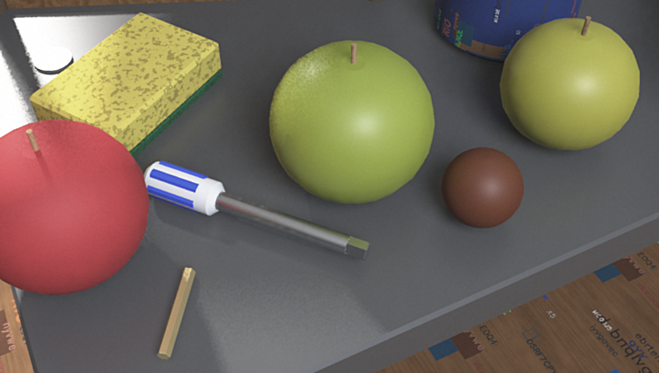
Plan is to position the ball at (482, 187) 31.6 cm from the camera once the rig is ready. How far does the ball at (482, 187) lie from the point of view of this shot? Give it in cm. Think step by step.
Real size ~ 3.8 cm
Opposite edges: (441, 187), (523, 187)
Size in the image = 523 - 441 = 82 px
Focal length ~ 760 px
Distance from the camera = focal length * real size / size in the image = 760 * 3.8 / 82 = 35.2 cm
